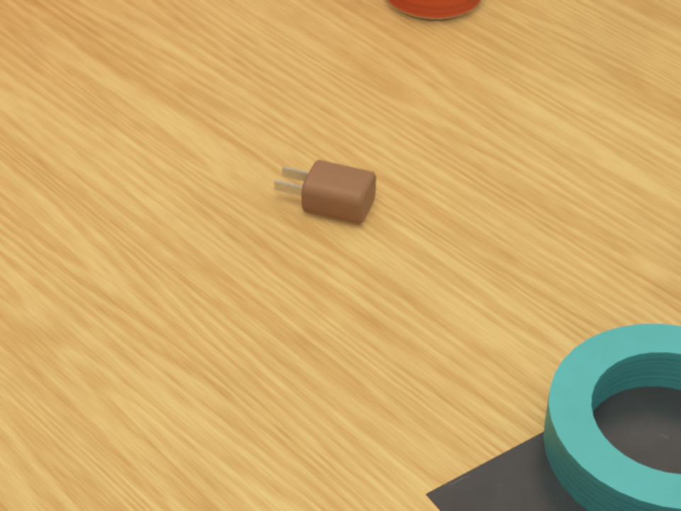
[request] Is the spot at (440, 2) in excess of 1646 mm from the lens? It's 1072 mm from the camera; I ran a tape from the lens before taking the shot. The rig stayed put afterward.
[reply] No
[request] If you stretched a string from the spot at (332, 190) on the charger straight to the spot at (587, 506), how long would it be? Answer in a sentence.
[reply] It comes to 258 mm.
